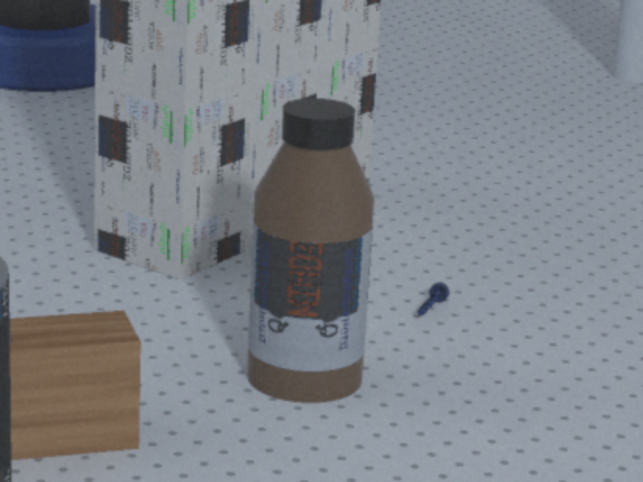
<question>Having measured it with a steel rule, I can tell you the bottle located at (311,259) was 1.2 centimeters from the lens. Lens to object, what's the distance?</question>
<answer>Roughly 76.9 centimeters. The 1.2 centimeters figure must have the wrong number or unit.</answer>
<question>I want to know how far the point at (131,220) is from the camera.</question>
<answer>92.2 centimeters</answer>
